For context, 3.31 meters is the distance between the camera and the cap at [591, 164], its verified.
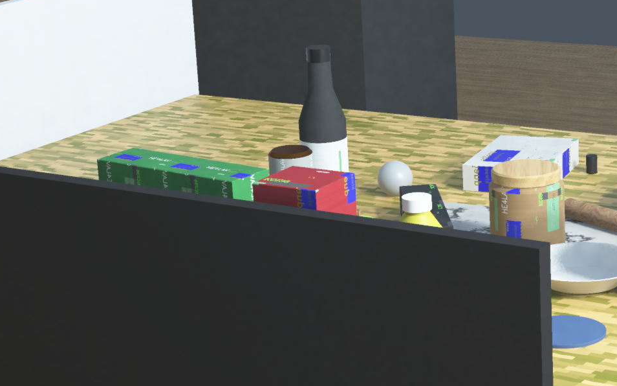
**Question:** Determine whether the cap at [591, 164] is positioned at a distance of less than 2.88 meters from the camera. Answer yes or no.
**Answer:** No.

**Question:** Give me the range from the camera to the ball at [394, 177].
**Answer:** Approx. 3.21 meters.

